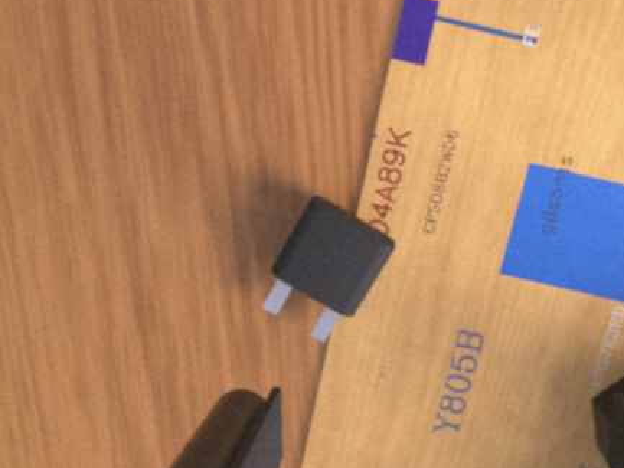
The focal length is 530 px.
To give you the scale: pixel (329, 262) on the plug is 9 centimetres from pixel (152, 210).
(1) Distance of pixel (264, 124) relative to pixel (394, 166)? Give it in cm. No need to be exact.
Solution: 6
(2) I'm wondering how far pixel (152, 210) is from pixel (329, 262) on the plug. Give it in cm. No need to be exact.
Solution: 9
